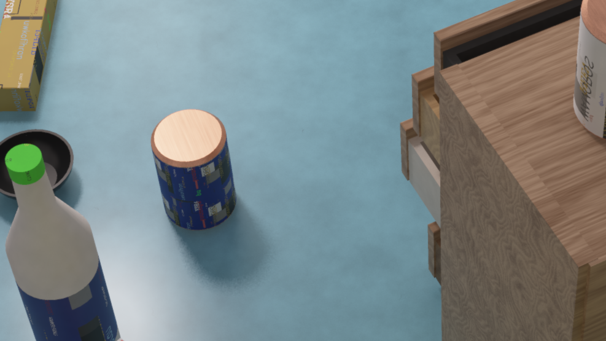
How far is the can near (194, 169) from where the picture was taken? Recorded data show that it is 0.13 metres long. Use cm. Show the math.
True size ≈ 13.0 cm, as given
Endpoints: (183, 110), (203, 229)
Size in pixels = √((203 - 183)² + (229 - 110)²) = 121 px
Focal length ≈ 1700 px
Depth = focal length · true size / size in pixels = 1700 · 13.0 / 121 = 182.6 cm
